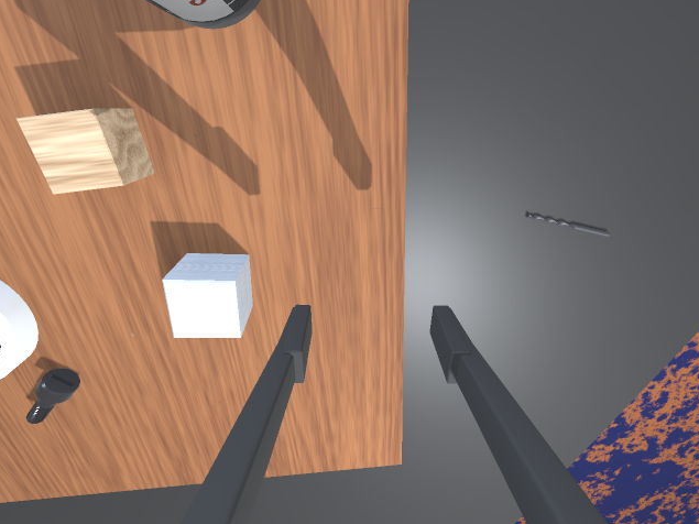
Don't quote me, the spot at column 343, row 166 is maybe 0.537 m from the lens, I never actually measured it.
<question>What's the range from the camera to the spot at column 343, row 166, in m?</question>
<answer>~0.207 m</answer>
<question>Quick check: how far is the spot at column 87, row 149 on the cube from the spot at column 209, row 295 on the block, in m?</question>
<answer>~0.091 m</answer>
